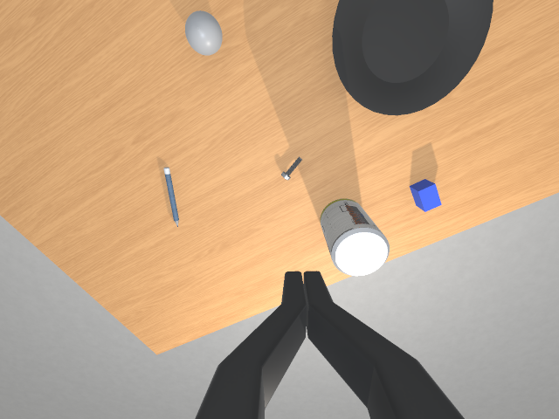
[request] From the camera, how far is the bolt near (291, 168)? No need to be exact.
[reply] The camera sees the bolt near (291, 168) at a depth of 35 centimeters.
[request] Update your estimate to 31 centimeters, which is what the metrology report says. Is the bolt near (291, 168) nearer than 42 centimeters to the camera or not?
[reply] Yes
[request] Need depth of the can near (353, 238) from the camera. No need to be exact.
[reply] The camera sees the can near (353, 238) at a depth of 25 centimeters.
